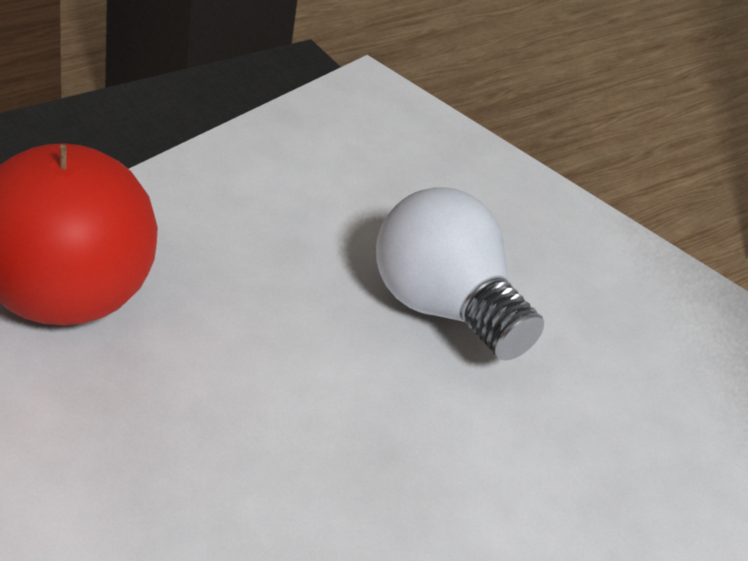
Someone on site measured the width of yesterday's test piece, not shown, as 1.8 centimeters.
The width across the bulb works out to 4.8 centimeters.
